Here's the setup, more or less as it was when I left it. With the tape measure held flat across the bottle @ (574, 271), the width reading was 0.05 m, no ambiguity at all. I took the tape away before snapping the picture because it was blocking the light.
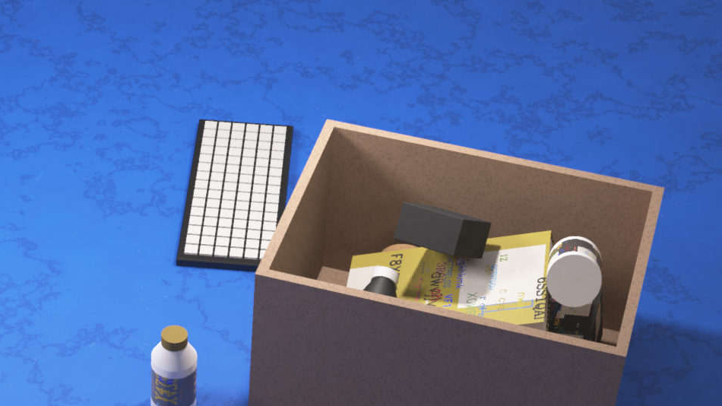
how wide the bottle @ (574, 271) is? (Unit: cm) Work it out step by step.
True span = 5.0 cm, as given
So the width is 5.0 cm.
